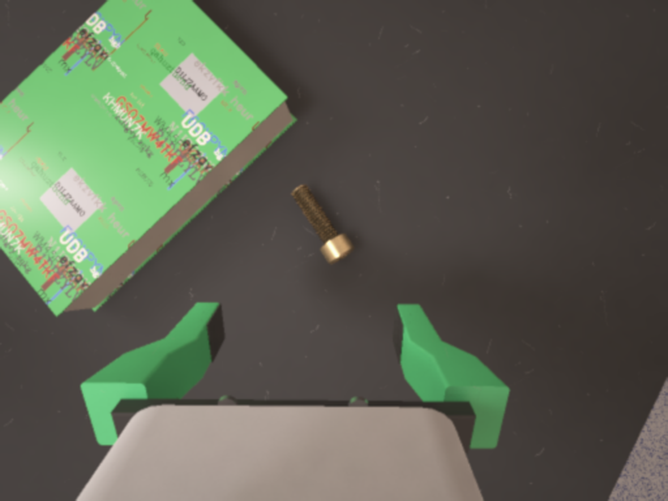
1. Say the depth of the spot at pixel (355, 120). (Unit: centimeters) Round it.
23 centimetres, roughly.
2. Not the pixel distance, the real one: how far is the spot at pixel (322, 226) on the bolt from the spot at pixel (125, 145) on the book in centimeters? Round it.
13 centimetres or so.
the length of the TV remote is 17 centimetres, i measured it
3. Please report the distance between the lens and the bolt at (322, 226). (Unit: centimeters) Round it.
I'd estimate 21 centimetres.
